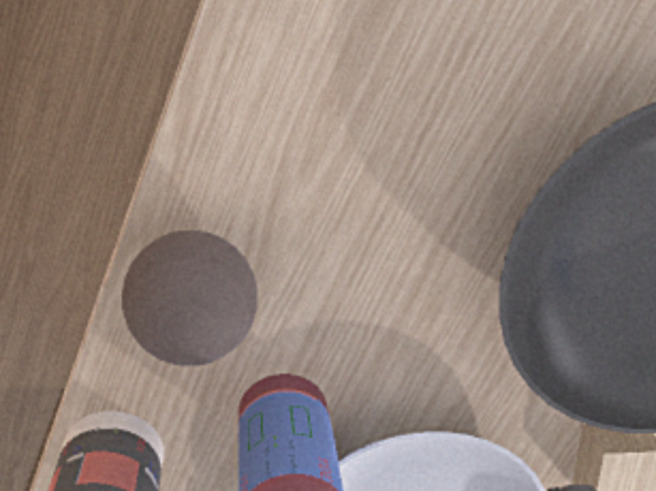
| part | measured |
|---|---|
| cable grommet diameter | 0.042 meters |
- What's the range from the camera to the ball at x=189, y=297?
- 0.317 meters
